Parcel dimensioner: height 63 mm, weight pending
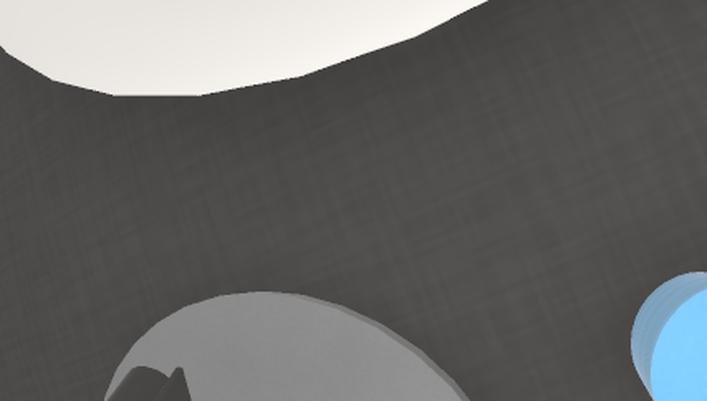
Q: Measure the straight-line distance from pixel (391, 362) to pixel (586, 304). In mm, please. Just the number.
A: 35
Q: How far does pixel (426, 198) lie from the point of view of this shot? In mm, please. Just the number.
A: 106
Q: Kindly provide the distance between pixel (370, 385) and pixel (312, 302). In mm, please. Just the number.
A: 18
